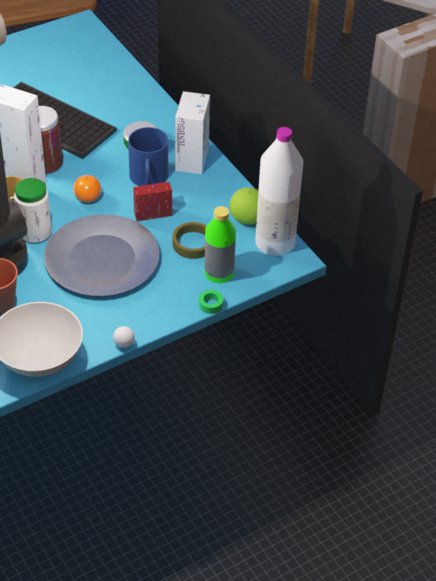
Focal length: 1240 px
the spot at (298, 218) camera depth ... 3.2 m
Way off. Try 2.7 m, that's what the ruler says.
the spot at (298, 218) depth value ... 2.7 m
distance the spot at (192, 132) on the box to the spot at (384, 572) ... 1 m
